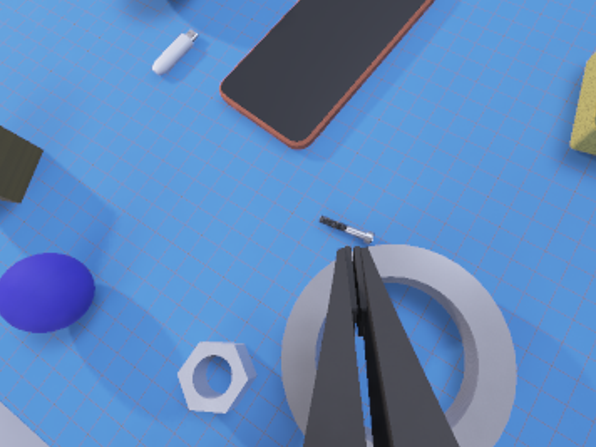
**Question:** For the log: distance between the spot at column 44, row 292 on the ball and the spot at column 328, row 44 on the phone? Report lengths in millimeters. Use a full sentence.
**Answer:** Taking depth into account, the spot at column 44, row 292 on the ball and the spot at column 328, row 44 on the phone are 217 mm apart.

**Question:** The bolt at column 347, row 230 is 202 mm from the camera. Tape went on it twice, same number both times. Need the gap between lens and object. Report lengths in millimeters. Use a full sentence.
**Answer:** Relative to the camera, the bolt at column 347, row 230 sits at a depth of 202 mm.

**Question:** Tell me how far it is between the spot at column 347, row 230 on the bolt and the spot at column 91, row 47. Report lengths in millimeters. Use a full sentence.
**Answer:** The Euclidean distance from the spot at column 347, row 230 on the bolt to the spot at column 91, row 47 measures 231 mm.

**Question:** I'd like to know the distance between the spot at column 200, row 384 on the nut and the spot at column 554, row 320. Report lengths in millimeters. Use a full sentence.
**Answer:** Measured in 3D, the distance from the spot at column 200, row 384 on the nut to the spot at column 554, row 320 is 184 mm.

